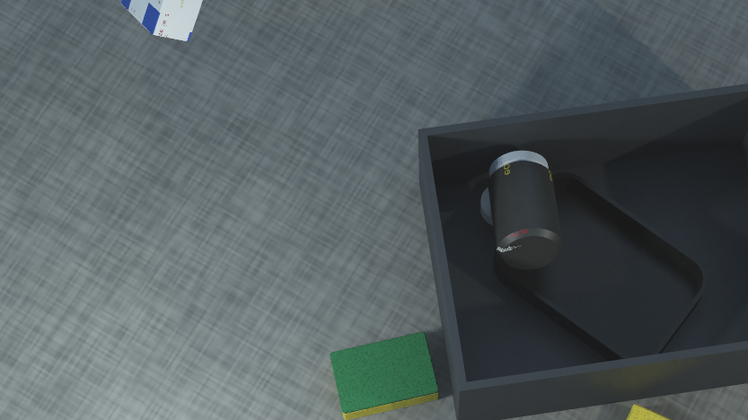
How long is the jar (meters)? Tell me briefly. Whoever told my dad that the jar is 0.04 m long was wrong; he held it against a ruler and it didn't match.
close to 0.14 m
